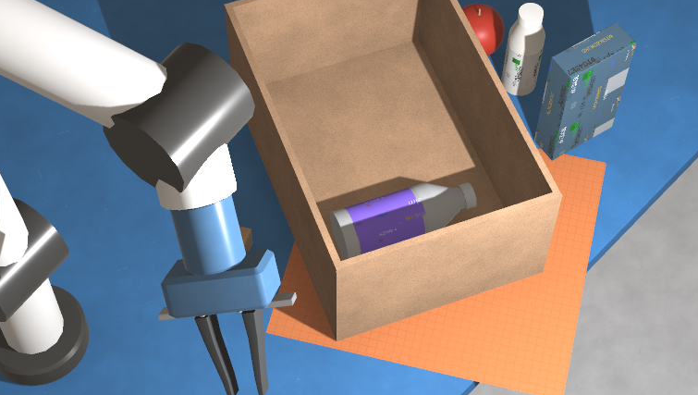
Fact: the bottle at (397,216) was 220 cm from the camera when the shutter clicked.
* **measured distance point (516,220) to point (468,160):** 31 cm
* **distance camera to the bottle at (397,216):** 220 cm
